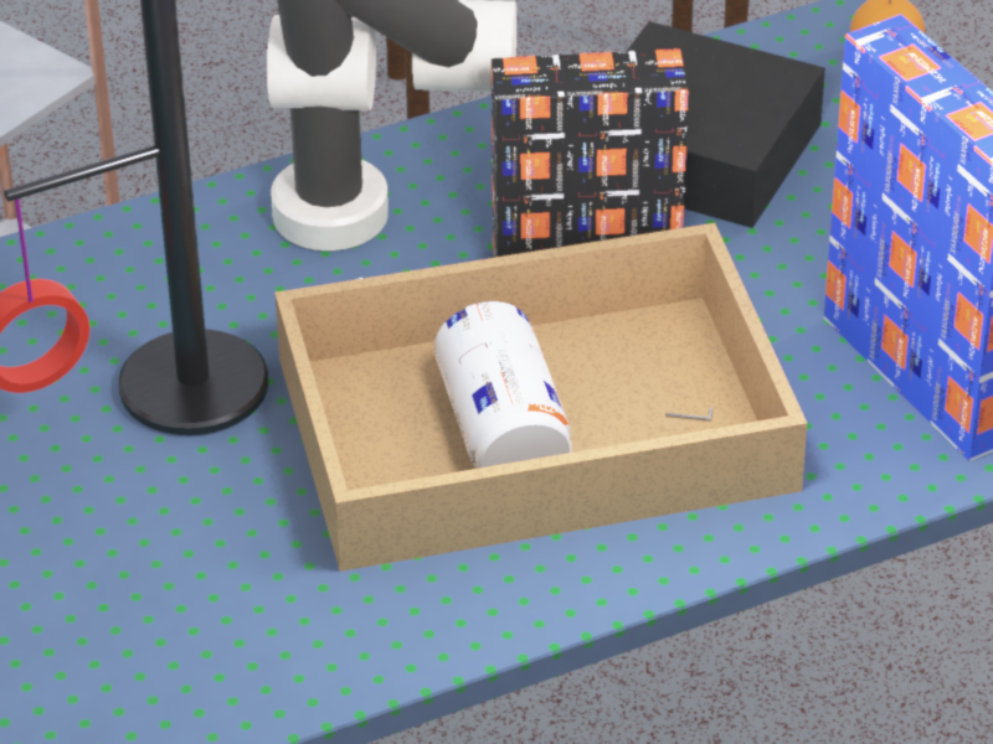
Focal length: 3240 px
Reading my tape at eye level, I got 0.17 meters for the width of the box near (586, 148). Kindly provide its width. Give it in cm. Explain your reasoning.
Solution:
Physical size = 17.0 cm (from the question)
So the width is 17.0 cm.
